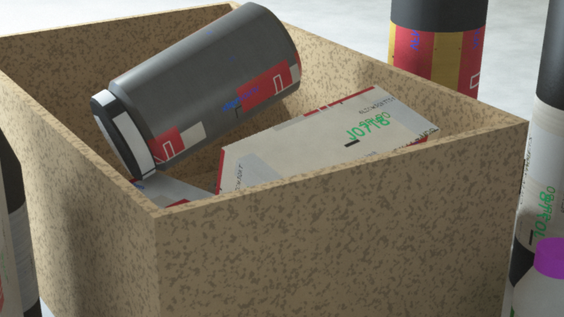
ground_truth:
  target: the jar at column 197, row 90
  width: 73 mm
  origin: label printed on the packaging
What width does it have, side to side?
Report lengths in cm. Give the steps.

True size: about 7.3 cm, as given
So the width is 7.3 cm.
